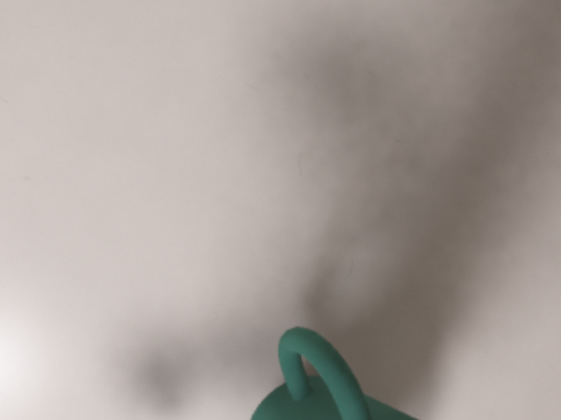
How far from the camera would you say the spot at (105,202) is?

210 mm

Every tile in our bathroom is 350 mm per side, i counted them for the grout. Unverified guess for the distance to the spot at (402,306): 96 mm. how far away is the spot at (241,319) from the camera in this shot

226 mm

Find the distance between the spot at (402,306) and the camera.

256 mm

